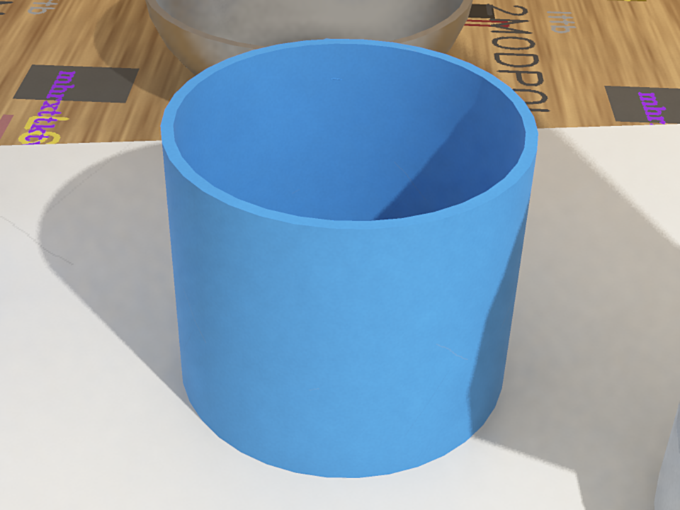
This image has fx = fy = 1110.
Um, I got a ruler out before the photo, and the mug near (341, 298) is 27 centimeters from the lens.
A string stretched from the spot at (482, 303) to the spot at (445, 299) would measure 1.5 centimeters.
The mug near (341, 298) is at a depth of 27 centimeters.
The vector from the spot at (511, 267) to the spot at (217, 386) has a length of 8.7 centimeters.
